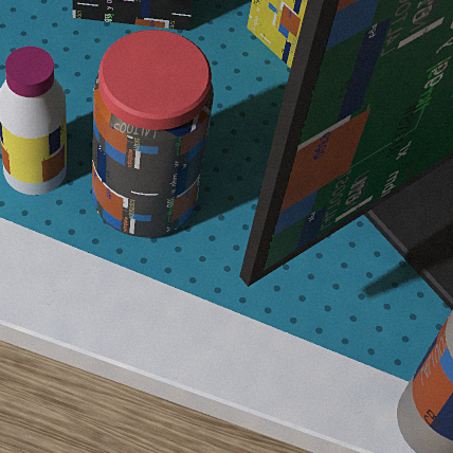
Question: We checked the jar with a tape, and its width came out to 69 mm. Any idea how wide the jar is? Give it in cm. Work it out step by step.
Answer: Actual size ≈ 6.9 cm, as given
Answer: 6.9 cm
